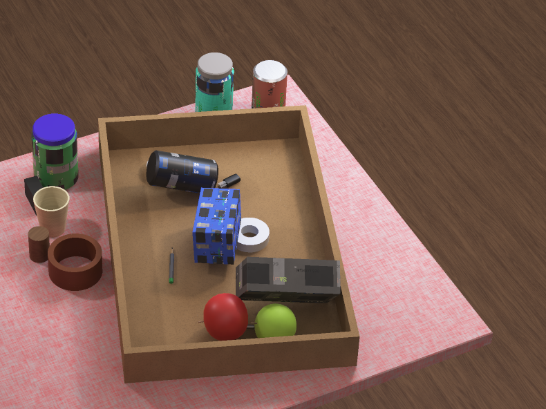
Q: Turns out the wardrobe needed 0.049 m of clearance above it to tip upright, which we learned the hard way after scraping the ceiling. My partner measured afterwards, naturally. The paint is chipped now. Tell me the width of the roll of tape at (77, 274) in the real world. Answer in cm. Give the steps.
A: Depth ≈ 345.8 cm
Edges: (48, 262), (101, 262)
Apparent span = 101 − 48 = 53 px
Focal length ≈ 1950 px
Actual span = depth × apparent span ÷ focal length = 345.8 × 53 ÷ 1950 = 9.4 cm
